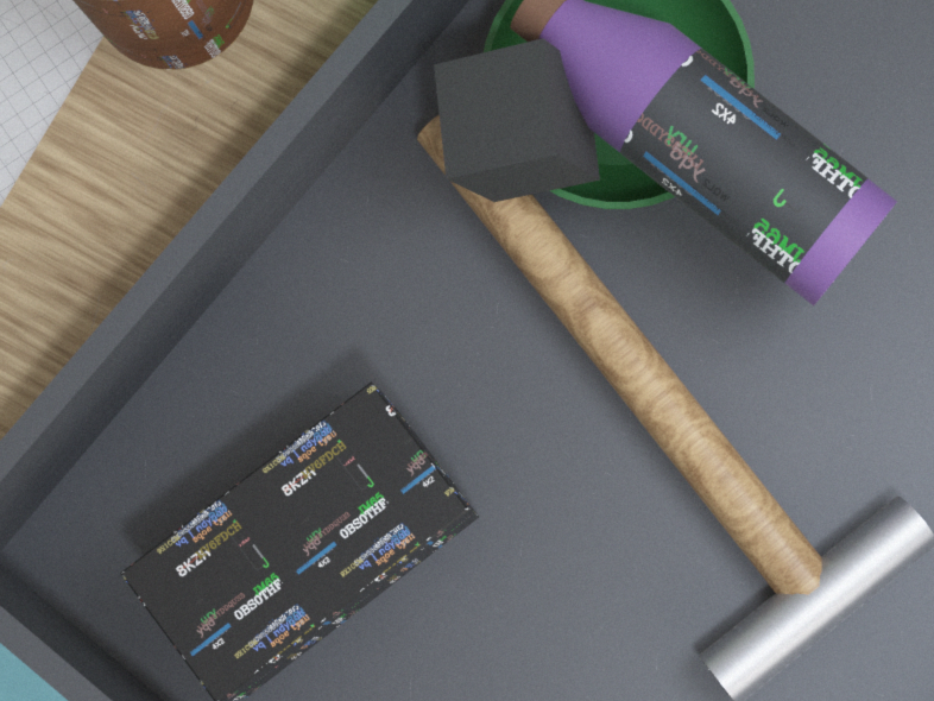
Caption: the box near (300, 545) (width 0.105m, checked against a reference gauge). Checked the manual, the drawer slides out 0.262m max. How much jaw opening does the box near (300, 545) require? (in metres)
0.105m
